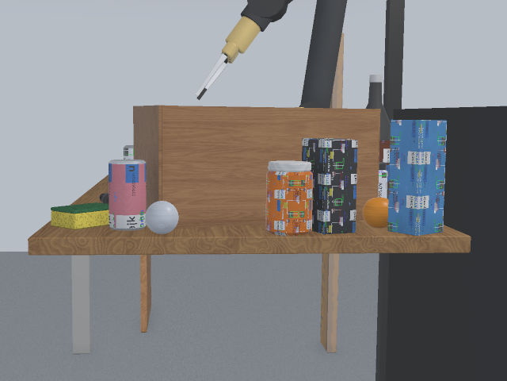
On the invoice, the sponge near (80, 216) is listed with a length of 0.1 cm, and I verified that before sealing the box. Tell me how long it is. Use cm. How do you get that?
0.1 cm can't be right, so I'll go by the picture.
Depth ≈ 135.9 cm
Edge pixels: (50, 219), (108, 213)
Span in pixels = √((108 − 50)² + (219 − 213)²) = 58 px
Focal length ≈ 750 px
True span = depth × span in pixels / focal length = 135.9 × 58 / 750 = 10.5 cm
